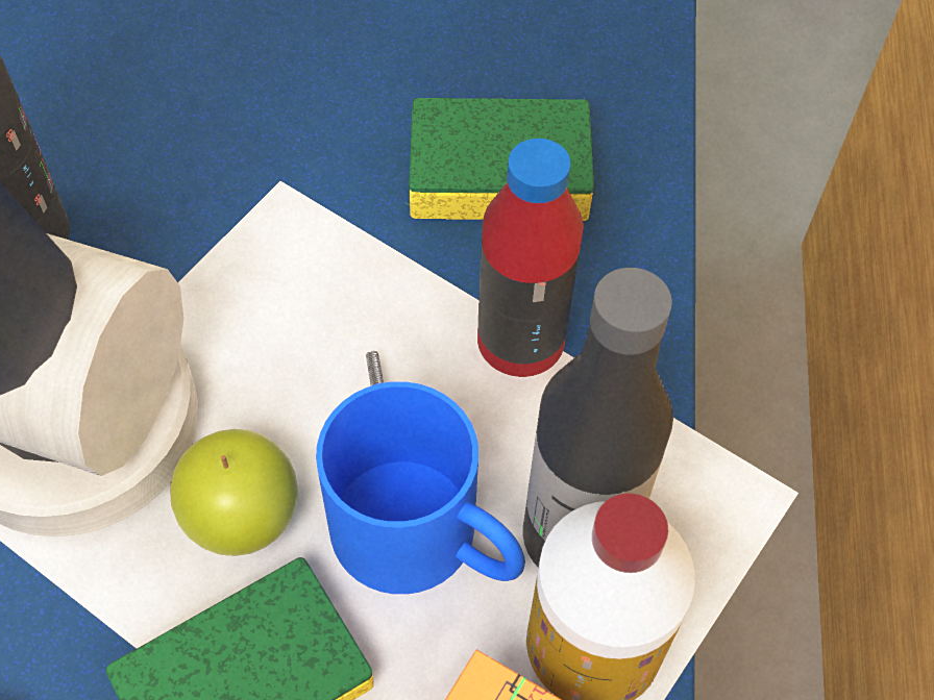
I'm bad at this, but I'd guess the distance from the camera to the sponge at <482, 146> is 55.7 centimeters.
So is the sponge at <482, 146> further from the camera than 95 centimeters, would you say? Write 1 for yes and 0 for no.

0

